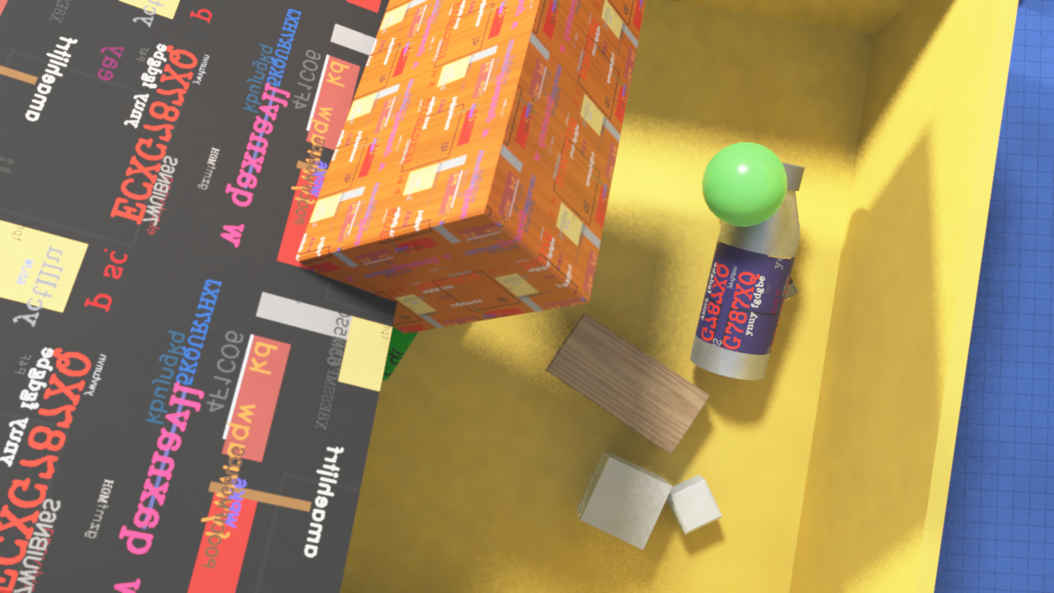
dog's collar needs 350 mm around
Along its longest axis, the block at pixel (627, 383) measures 86 mm.
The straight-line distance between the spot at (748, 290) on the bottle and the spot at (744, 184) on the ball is 68 mm.
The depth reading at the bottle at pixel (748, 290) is 510 mm.
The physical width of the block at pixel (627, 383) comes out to 39 mm.
